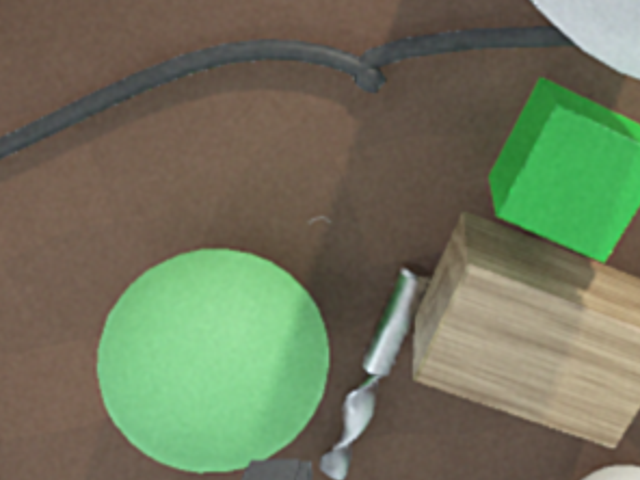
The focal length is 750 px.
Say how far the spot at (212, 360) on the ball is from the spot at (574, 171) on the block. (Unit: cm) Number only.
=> 9.2
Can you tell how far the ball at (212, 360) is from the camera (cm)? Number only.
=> 17.3
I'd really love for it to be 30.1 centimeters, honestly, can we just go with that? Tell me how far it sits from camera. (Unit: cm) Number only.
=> 17.3
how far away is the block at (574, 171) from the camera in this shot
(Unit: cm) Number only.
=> 16.6
